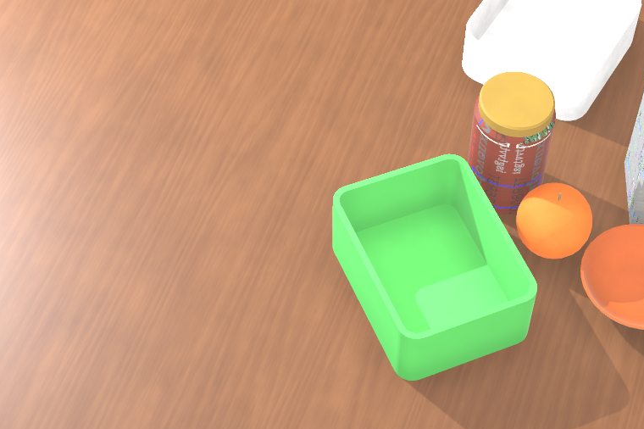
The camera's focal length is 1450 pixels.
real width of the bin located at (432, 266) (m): 0.16
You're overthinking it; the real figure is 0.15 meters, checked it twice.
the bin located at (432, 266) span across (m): 0.15
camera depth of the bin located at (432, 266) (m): 1.4
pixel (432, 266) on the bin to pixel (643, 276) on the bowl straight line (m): 0.21
